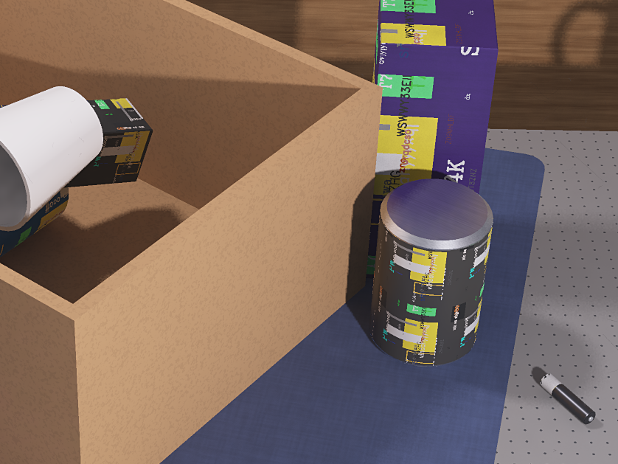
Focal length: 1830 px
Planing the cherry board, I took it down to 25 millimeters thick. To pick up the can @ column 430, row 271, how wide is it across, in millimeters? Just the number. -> 72
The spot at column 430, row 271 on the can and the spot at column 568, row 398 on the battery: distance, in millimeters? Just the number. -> 128
